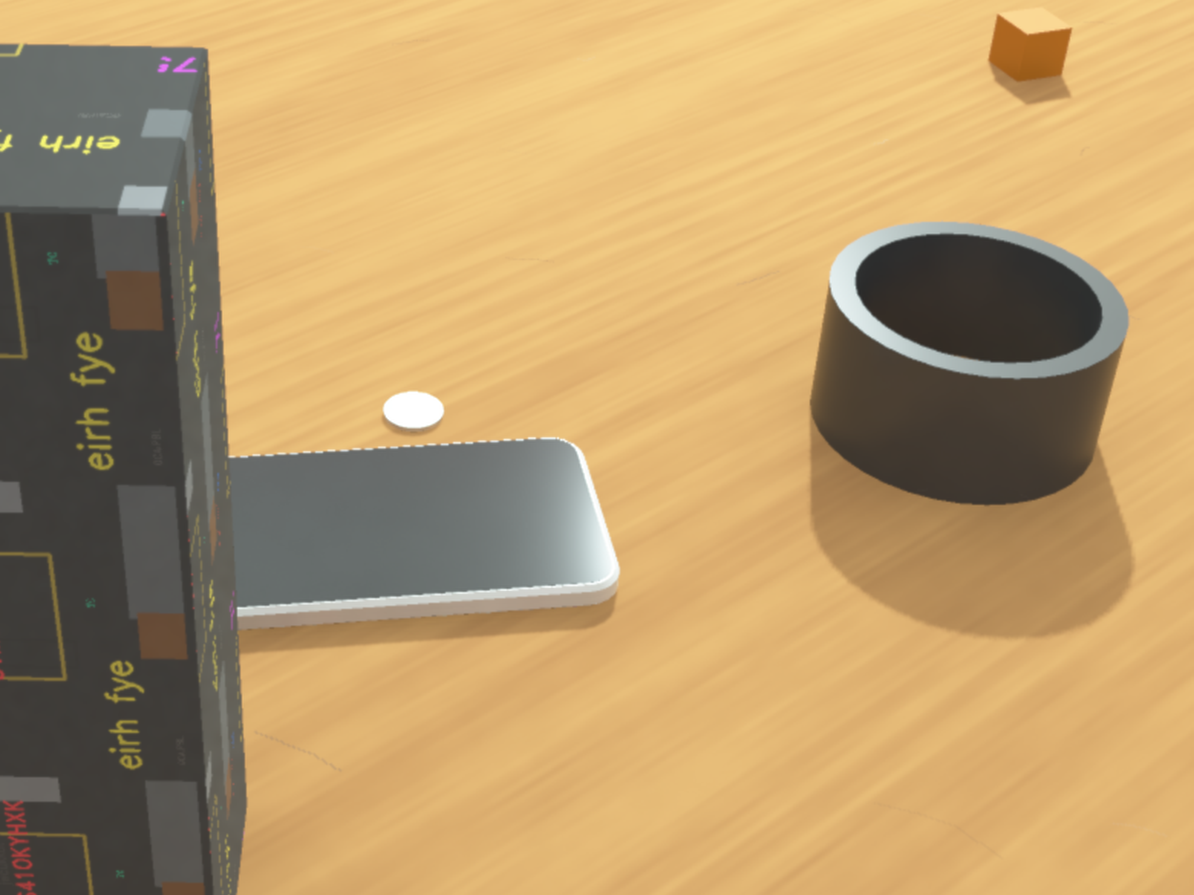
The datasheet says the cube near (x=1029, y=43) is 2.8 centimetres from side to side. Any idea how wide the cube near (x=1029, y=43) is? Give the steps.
Physical size = 2.8 cm (given)
So the width is 2.8 cm.
